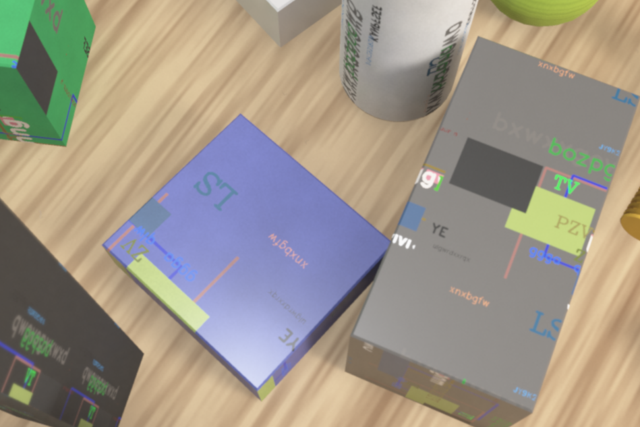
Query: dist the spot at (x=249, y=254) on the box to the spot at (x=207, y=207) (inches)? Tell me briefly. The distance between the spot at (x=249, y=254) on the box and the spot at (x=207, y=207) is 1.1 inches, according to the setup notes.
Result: 1.1 inches, going by the figure you gave.
